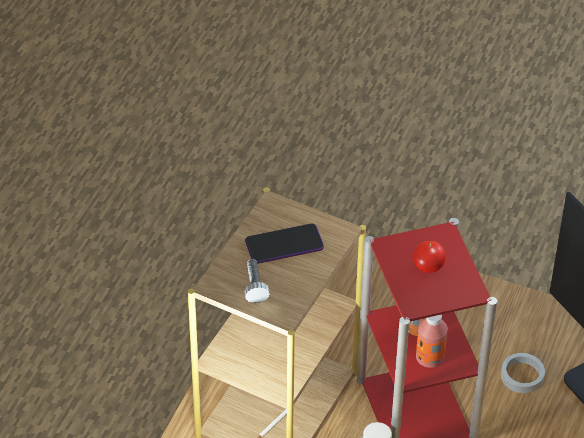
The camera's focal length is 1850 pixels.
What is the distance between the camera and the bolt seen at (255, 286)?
Along the camera's viewing axis, the bolt seen at (255, 286) is 3.62 m out.
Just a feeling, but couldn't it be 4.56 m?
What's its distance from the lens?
The distance between the lens and the bolt seen at (255, 286) is 3.62 m.
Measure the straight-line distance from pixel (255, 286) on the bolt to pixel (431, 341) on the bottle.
Straight-line distance, pixel (255, 286) on the bolt to pixel (431, 341) on the bottle: 0.42 m.
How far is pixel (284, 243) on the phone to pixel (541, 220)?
The vector from pixel (284, 243) on the phone to pixel (541, 220) has a length of 2 m.
